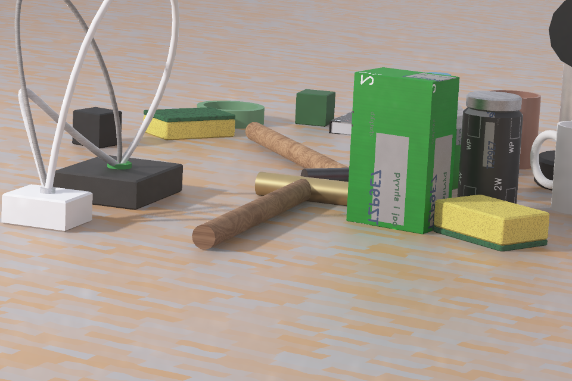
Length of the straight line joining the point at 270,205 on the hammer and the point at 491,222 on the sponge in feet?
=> approximately 0.8 ft
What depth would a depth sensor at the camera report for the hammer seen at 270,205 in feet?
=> approximately 6.6 ft
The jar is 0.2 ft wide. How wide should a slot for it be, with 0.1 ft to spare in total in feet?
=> 0.3 ft
